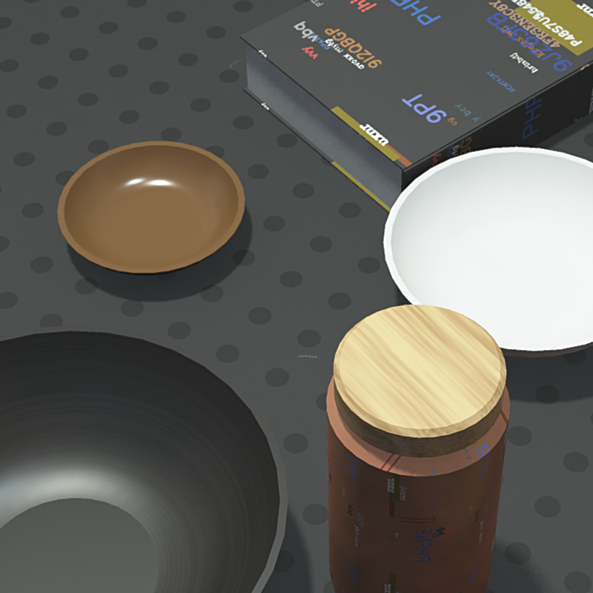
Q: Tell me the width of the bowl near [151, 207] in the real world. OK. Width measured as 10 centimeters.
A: 10 centimeters.
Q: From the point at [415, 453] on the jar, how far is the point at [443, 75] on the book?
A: 34.5 centimeters.
